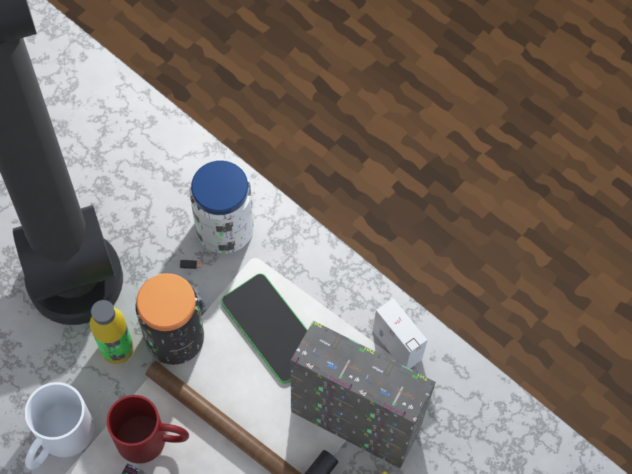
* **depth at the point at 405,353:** 1.75 metres
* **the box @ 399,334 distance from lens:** 1.74 metres
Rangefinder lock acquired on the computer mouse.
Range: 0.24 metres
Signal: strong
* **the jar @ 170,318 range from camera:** 1.67 metres
